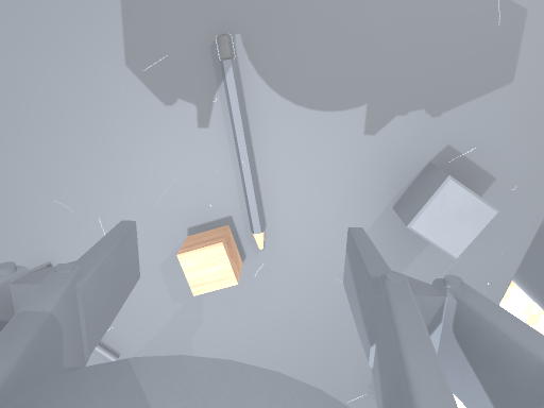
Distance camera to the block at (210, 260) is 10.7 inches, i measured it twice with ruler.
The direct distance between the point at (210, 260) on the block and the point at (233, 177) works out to 2.2 inches.
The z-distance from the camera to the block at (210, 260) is 10.7 inches.
